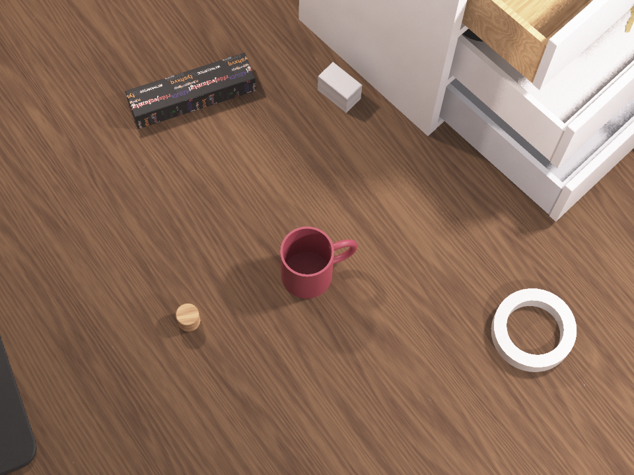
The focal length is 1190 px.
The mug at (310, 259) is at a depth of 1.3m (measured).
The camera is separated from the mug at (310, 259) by 1.3m.
